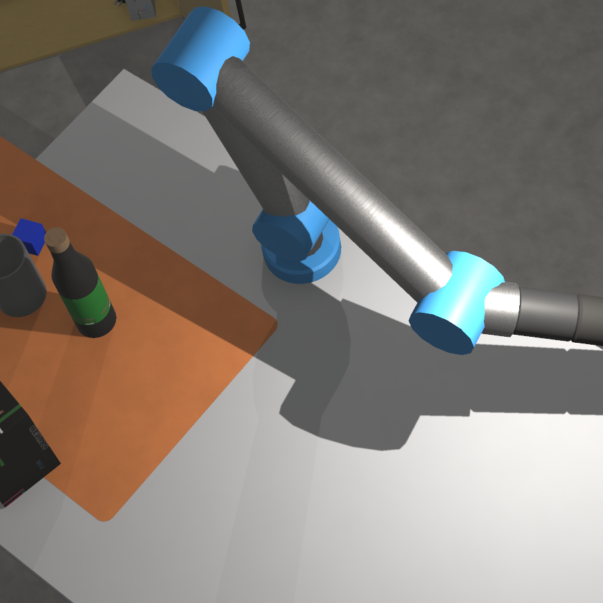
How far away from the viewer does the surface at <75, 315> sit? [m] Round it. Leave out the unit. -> 2
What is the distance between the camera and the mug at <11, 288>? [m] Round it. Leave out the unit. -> 2
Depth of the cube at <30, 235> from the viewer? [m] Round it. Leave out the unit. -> 2.1
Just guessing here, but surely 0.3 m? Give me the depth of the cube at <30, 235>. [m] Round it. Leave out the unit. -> 2.1
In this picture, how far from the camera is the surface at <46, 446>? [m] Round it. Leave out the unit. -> 1.9
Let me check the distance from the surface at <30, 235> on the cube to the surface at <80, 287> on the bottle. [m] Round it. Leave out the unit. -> 0.2
